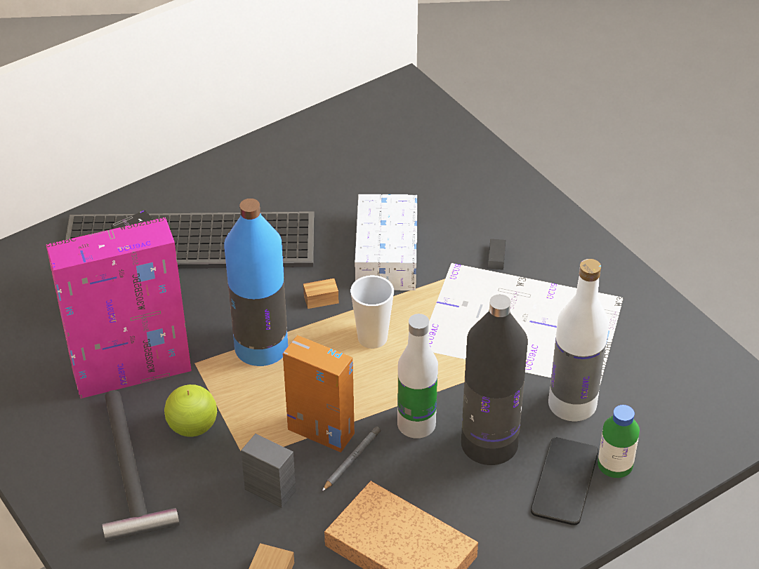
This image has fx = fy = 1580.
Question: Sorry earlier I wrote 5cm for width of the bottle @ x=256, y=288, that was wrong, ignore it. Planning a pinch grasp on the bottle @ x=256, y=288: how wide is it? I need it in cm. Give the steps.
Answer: Depth ≈ 244.6 cm
Edges: (228, 284), (284, 280)
Apparent span = √((284 − 228)² + (284 − 280)²) = 56 px
True span = depth × apparent span ÷ focal length = 244.6 × 56 ÷ 1580 = 8.7 cm
